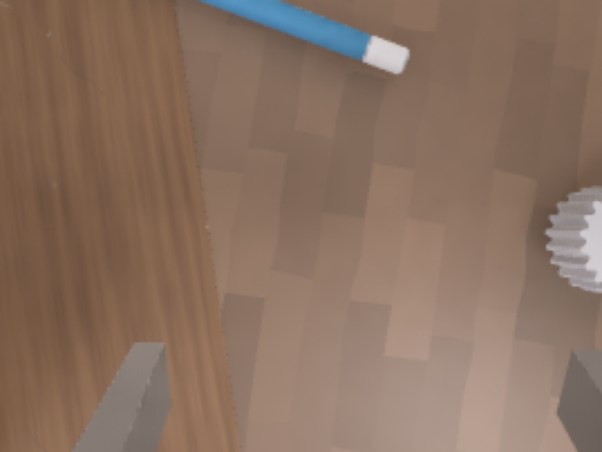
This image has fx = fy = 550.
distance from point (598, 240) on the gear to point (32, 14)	19 centimetres
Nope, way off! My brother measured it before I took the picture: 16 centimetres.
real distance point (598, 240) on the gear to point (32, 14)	16 centimetres
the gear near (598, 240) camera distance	14 centimetres
